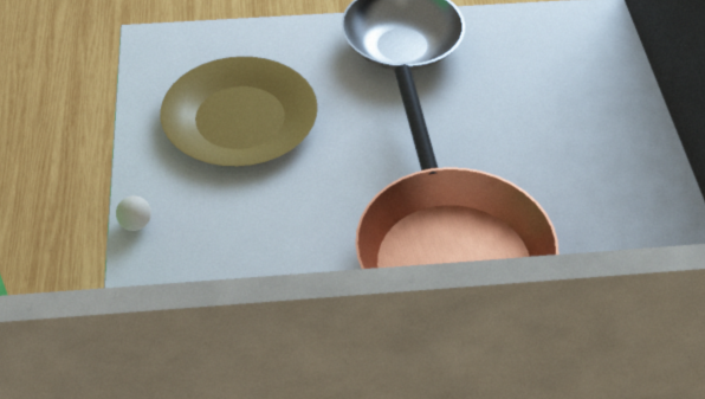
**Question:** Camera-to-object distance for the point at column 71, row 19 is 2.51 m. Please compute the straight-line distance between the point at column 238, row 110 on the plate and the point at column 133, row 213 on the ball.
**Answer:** 0.2 m

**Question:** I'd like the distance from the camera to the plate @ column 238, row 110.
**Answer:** 1.27 m

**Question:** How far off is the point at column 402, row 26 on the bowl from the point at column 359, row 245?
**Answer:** 0.37 m

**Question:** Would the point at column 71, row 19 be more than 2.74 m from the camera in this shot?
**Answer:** no

